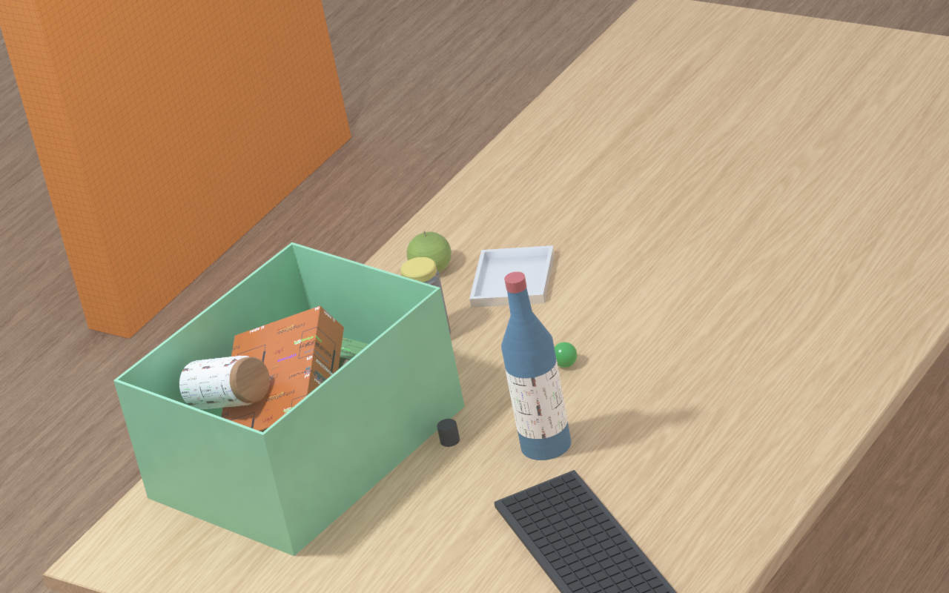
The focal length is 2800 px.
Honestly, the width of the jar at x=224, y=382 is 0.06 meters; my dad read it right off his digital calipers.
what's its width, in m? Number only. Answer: 0.06
